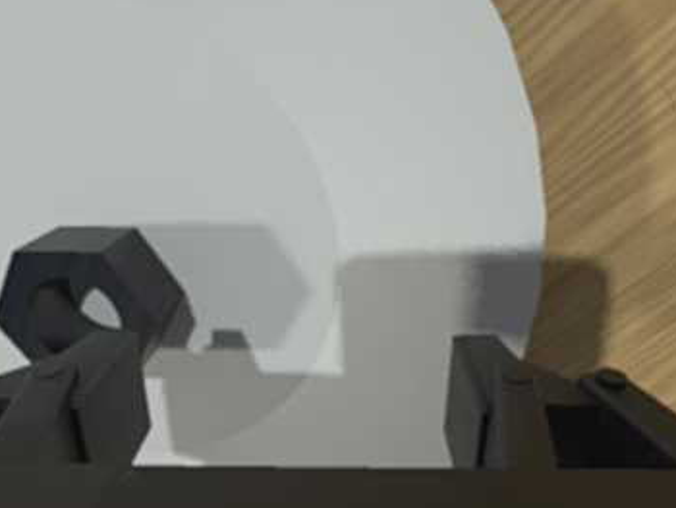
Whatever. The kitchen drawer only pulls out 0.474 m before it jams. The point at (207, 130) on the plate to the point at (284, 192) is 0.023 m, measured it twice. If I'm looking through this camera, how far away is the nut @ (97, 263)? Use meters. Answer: 0.125 m
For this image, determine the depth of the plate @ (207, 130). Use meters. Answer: 0.131 m
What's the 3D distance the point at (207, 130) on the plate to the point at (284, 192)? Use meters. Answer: 0.023 m
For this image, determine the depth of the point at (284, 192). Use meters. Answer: 0.135 m
